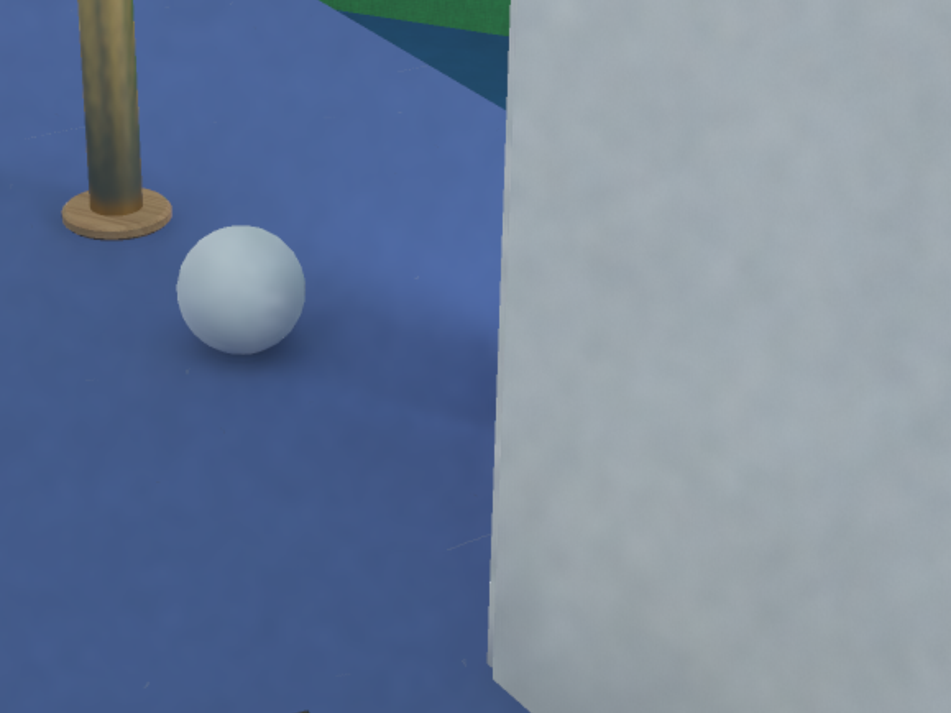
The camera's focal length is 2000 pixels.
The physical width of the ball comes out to 2 inches.
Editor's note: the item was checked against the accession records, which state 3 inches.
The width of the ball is 3 inches.
